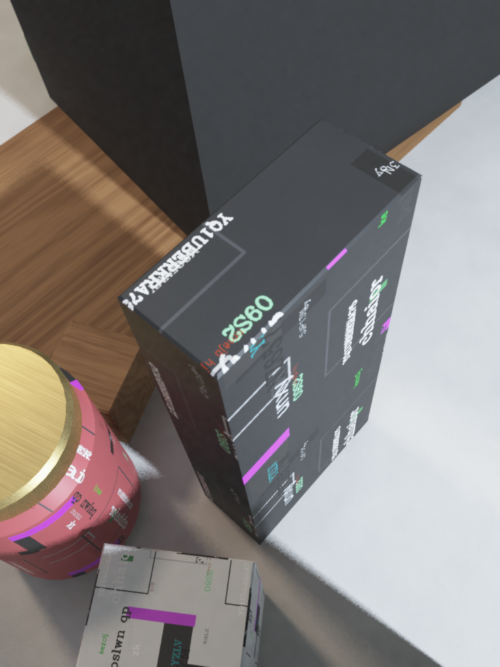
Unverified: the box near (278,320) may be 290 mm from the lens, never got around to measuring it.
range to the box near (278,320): 165 mm
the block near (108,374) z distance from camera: 317 mm
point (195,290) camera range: 170 mm
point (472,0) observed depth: 374 mm
